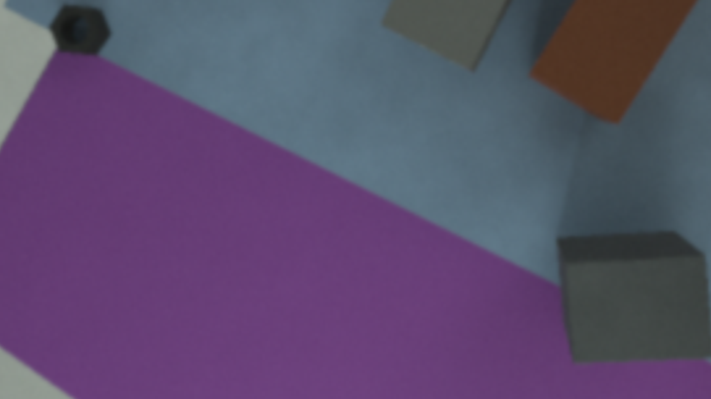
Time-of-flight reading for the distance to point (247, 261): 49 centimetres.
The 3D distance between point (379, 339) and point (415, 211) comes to 8 centimetres.
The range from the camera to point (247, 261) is 49 centimetres.
